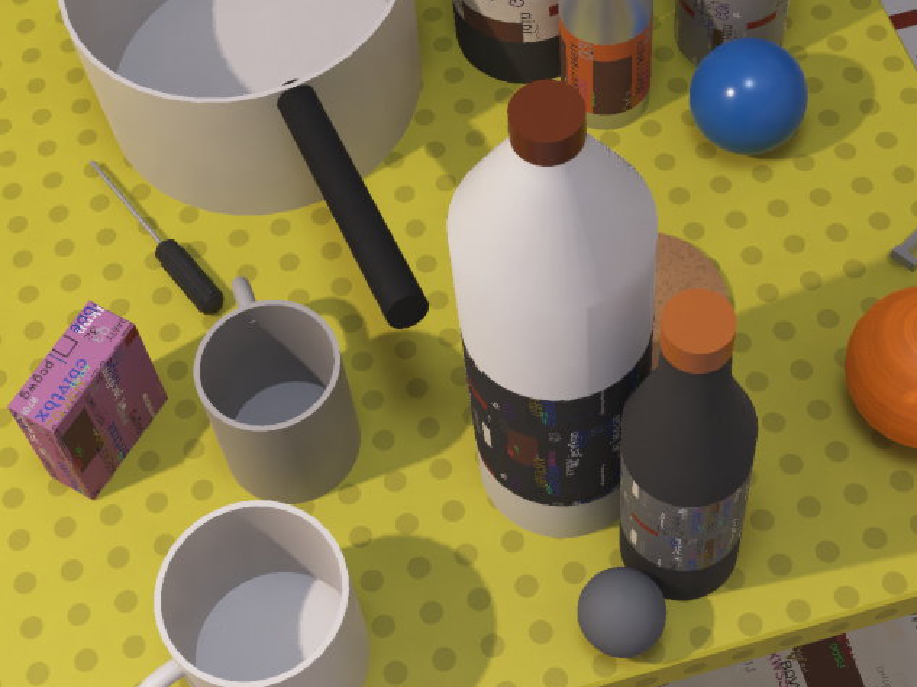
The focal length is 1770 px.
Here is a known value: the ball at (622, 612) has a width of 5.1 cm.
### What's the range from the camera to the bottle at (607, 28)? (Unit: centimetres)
119

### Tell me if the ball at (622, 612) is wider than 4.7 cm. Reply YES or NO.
YES

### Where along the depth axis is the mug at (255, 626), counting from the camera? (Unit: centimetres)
110.3

